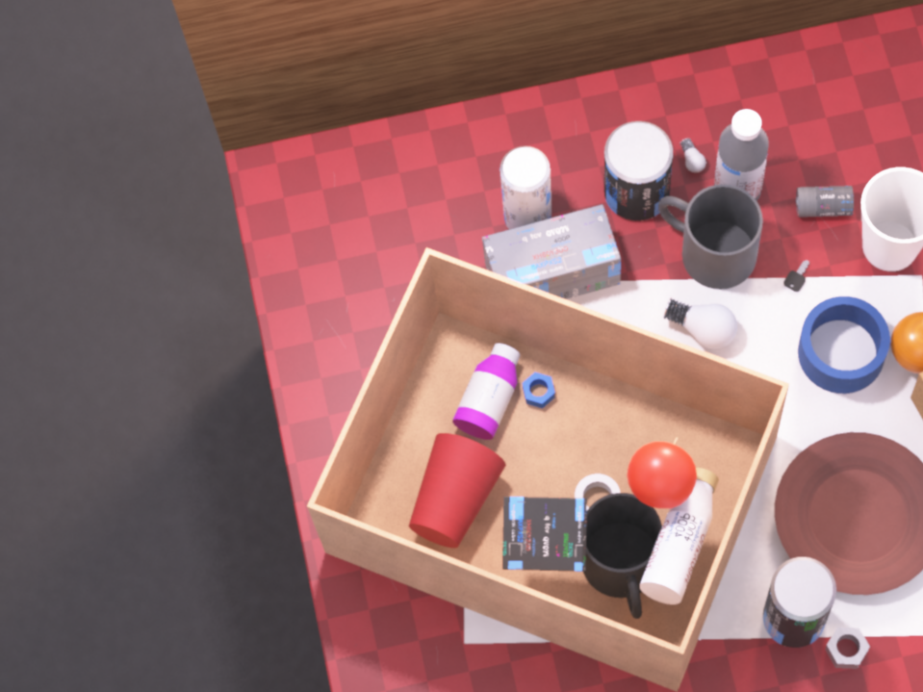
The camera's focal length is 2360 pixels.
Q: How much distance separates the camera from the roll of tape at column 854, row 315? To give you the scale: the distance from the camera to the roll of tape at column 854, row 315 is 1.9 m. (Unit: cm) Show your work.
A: Distance from the camera = 190.0 cm (from the question)
So the depth is 190.0 cm.
